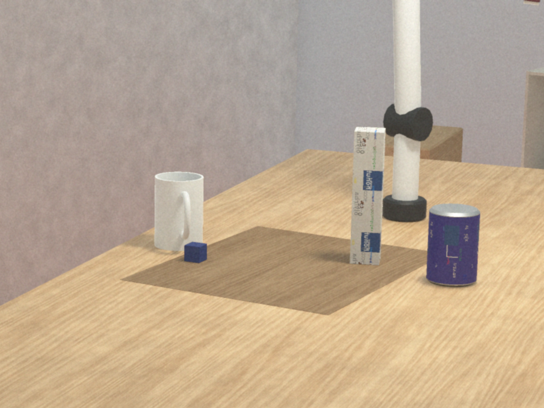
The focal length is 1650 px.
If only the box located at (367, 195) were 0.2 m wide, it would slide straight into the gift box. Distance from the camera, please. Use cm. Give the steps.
Real size: about 4.5 cm
Opposite edges: (352, 195), (382, 196)
Size in the image = sqrt((382 - 352)^2 + (196 - 195)^2) = 30 px
Depth = focal length * real size / size in the image = 1650 * 4.5 / 30 = 247.5 cm
